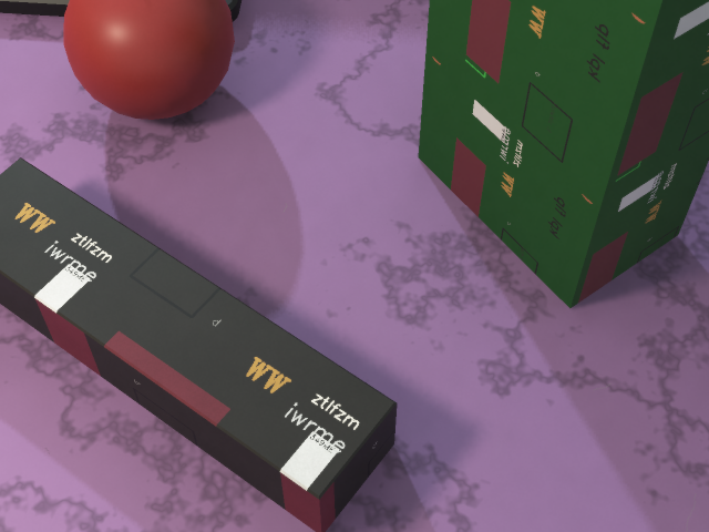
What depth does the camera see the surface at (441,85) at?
45.2 centimetres from the camera.
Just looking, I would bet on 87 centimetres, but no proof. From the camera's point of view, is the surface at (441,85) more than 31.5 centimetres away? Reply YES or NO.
YES
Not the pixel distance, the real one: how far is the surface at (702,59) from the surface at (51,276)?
~25 centimetres
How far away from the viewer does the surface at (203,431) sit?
About 40.3 centimetres from the camera.
